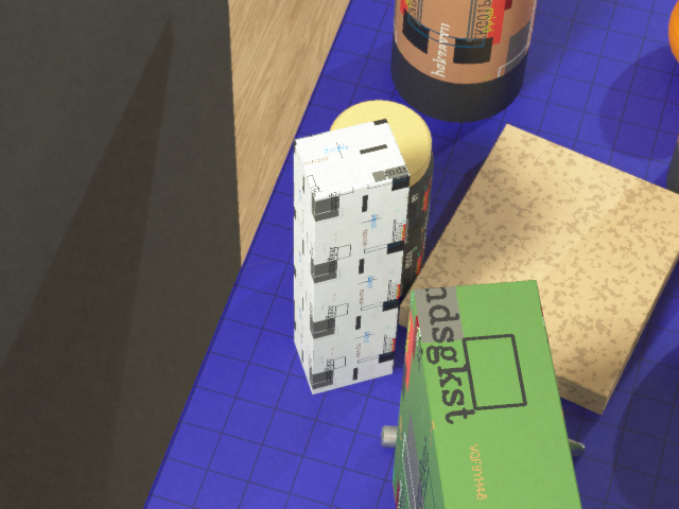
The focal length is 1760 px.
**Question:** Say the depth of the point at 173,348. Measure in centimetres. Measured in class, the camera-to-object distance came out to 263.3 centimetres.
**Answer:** 263.3 centimetres

